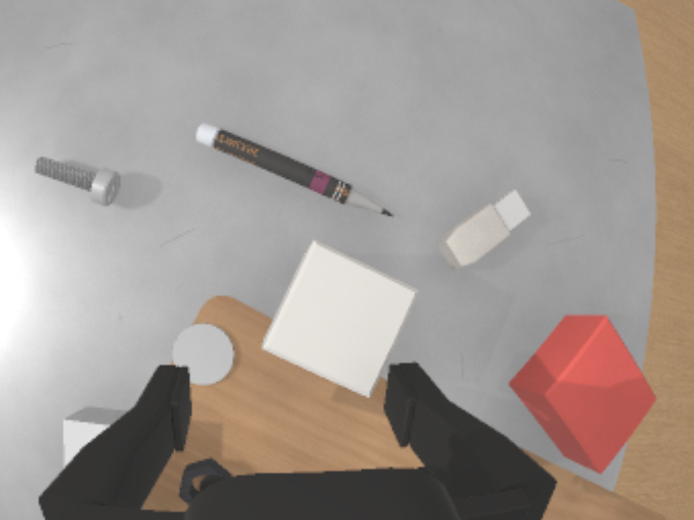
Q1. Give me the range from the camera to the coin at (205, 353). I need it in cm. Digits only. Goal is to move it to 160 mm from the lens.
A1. 17.6

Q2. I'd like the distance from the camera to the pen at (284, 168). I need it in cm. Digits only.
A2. 18.3

